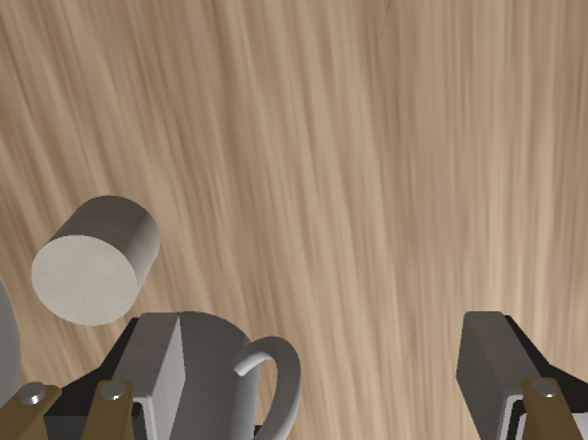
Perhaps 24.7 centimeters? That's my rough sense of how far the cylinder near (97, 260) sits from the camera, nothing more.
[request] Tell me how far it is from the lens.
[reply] The cylinder near (97, 260) sits 22.2 centimeters from the camera.
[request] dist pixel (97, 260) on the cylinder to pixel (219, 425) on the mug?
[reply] Straight-line distance, pixel (97, 260) on the cylinder to pixel (219, 425) on the mug: 8.2 centimeters.
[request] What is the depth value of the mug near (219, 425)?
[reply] The mug near (219, 425) has a depth from the camera of 22.4 centimeters.
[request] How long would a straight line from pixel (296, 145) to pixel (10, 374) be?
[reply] Between pixel (296, 145) and pixel (10, 374), the distance is 17.9 centimeters.
